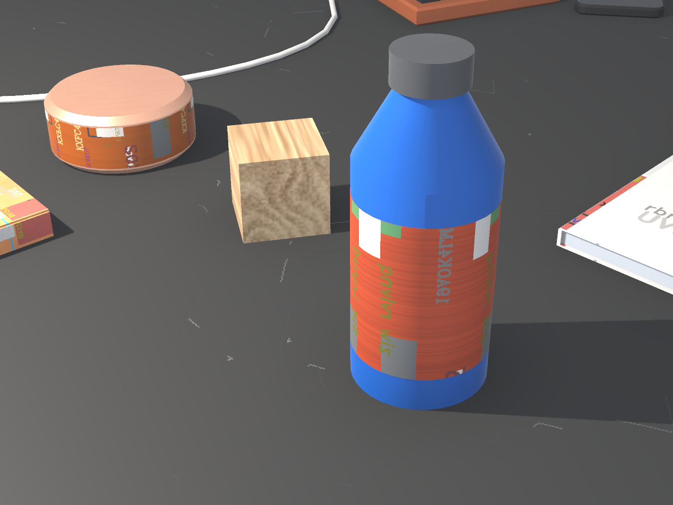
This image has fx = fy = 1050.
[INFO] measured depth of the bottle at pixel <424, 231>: 37 cm.
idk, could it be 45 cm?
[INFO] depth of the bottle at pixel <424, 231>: 37 cm.
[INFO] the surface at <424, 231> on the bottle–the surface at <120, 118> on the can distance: 26 cm.
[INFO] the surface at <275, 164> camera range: 51 cm.
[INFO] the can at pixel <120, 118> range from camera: 57 cm.
